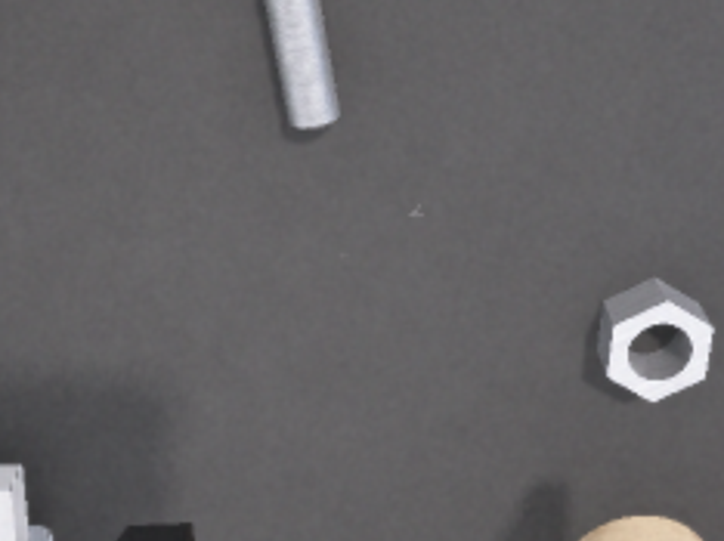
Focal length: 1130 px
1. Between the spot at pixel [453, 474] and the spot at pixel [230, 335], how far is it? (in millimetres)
approximately 47 mm
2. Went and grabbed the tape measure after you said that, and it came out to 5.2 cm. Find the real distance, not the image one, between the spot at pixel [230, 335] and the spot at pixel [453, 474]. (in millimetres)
52 mm
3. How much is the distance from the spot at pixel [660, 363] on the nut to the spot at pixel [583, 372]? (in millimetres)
approximately 15 mm
